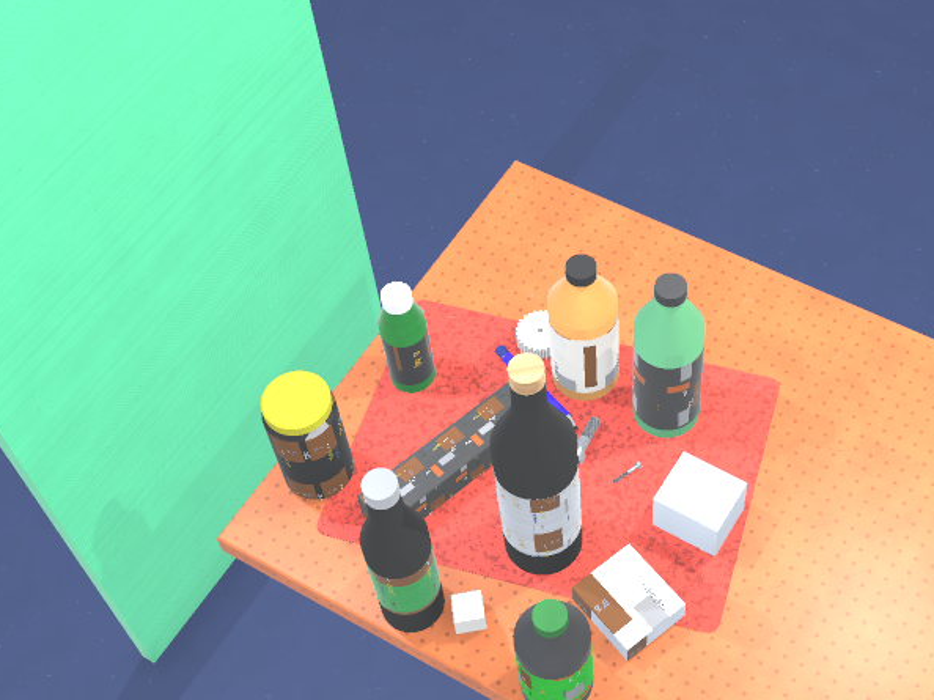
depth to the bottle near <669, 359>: 139 cm
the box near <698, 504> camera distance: 140 cm
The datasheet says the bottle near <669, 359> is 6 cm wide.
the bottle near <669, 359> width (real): 6 cm
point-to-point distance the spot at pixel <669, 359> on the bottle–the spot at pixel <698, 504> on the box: 13 cm
